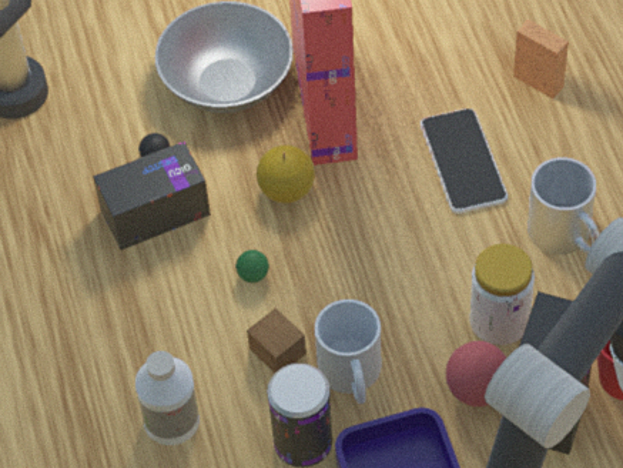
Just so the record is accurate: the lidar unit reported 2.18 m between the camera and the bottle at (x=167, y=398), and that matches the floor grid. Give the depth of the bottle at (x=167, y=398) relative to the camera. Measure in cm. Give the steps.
Depth ≈ 218.0 cm (as stated)
There's nothing to calculate: the depth is 218.0 cm.
